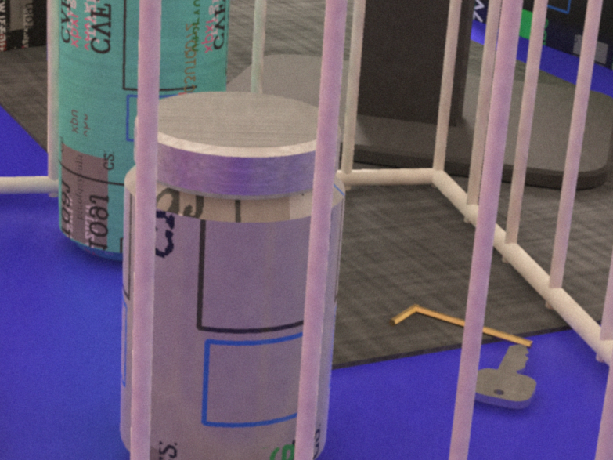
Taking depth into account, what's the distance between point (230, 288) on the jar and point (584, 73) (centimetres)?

As the crow flies, point (230, 288) on the jar to point (584, 73) is 20.3 centimeters.

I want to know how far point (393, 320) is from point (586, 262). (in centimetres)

The straight-line distance between point (393, 320) and point (586, 262) is 11.8 centimeters.

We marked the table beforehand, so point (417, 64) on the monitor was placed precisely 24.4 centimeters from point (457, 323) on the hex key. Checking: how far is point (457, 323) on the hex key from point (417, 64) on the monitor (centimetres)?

A straight line from point (457, 323) on the hex key to point (417, 64) on the monitor would be 24.4 centimeters long.

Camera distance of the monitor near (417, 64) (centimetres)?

The camera is separated from the monitor near (417, 64) by 76.2 centimeters.

